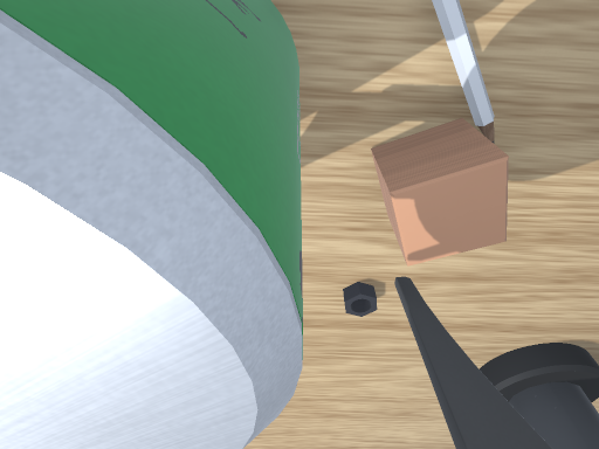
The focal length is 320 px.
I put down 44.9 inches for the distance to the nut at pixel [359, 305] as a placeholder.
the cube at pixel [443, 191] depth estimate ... 4.4 inches
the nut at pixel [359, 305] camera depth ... 8 inches
